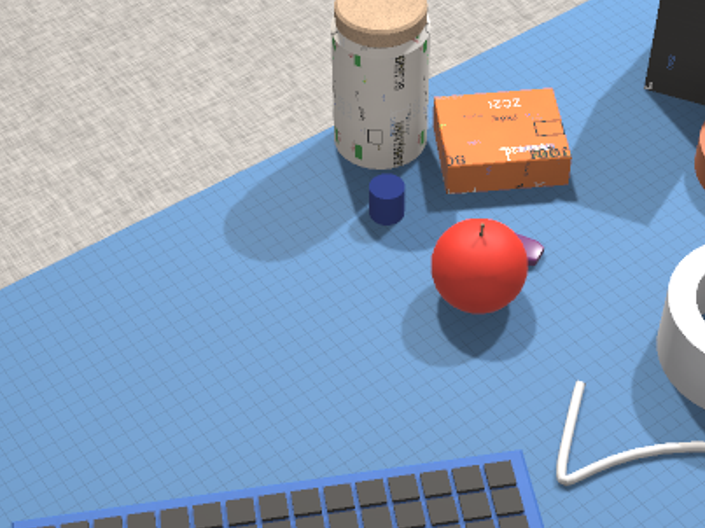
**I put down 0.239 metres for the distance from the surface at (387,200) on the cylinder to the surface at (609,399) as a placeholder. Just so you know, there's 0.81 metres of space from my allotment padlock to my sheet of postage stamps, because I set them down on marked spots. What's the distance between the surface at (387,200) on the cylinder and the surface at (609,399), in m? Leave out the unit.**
0.203

